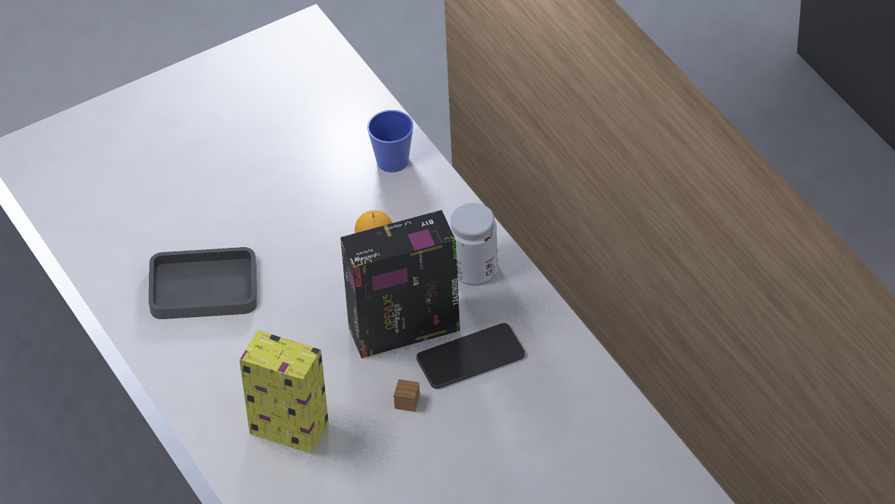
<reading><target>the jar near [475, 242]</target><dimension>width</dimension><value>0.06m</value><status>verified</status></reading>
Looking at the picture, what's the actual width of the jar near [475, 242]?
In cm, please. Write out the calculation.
Physical size ≈ 6.0 cm (your figure)
No estimate is needed, so the answer is 6.0 cm.
